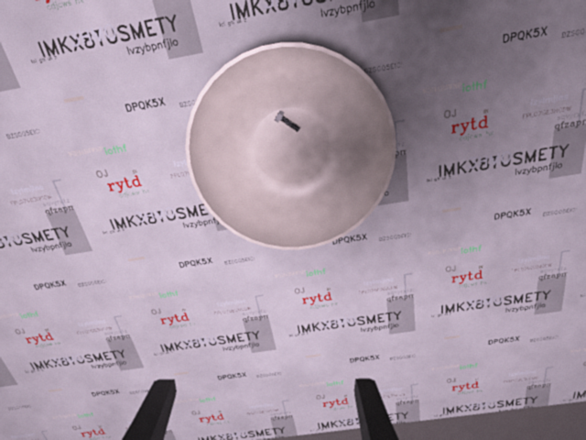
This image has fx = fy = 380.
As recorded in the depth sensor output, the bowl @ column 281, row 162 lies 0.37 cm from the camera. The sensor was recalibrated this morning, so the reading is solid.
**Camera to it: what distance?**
It looks closer to 0.366 meters, so I'd double-check that 0.37 cm.

